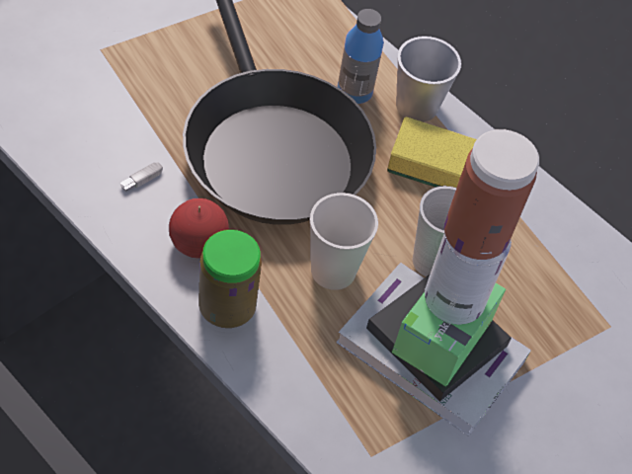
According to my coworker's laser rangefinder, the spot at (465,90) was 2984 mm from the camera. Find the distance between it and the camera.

It's 2984 mm away.

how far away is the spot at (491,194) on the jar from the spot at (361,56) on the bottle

It comes to 508 mm.

